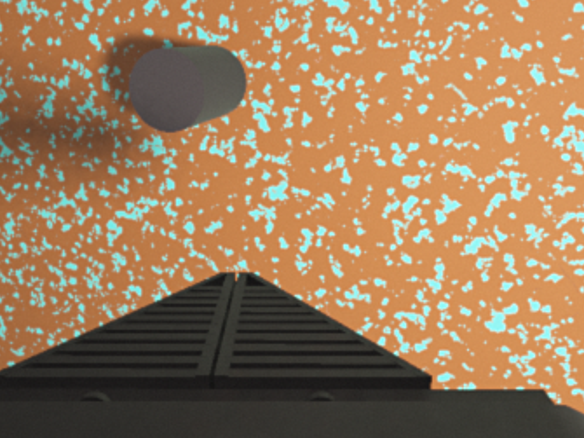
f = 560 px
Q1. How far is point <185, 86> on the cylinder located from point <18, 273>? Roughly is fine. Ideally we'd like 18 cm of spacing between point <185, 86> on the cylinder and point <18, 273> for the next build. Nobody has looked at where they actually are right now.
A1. 24 cm

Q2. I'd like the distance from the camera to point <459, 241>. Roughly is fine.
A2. 32 cm

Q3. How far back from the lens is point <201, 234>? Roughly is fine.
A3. 37 cm

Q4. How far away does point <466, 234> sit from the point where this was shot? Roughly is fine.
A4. 32 cm

